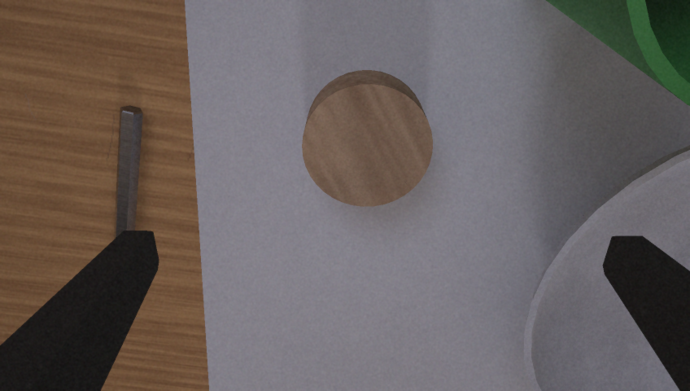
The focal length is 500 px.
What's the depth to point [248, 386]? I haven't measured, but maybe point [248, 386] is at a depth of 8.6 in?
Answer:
10.5 in.
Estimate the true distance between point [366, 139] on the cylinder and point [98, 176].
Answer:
4.7 in.
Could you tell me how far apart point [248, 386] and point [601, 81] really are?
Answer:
8.8 in.
